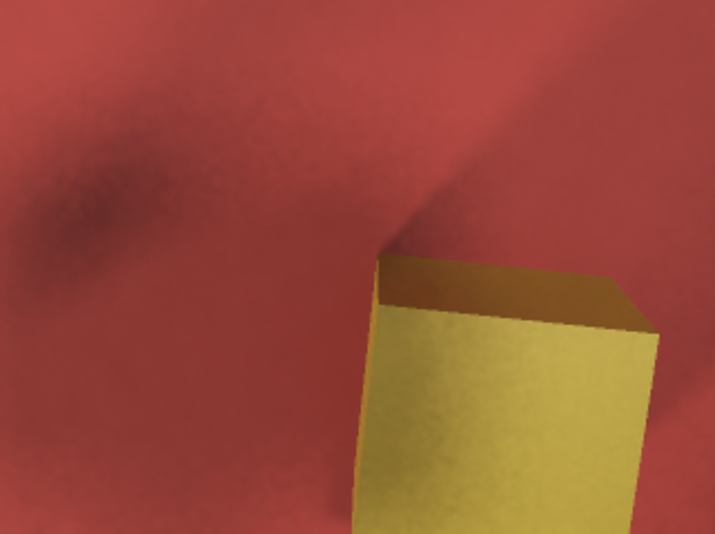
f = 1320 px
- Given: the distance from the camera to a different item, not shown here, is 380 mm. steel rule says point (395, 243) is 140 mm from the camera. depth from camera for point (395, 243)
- 140 mm
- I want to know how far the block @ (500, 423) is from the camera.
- ~118 mm
